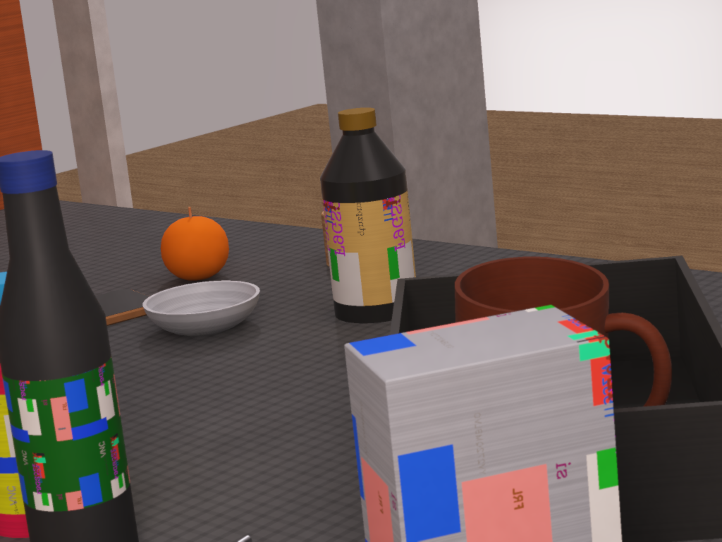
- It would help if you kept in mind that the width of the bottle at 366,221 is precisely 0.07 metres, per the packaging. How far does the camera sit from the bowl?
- 1.39 metres
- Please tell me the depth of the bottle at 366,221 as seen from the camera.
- 1.3 metres
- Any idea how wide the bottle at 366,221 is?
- 0.07 metres
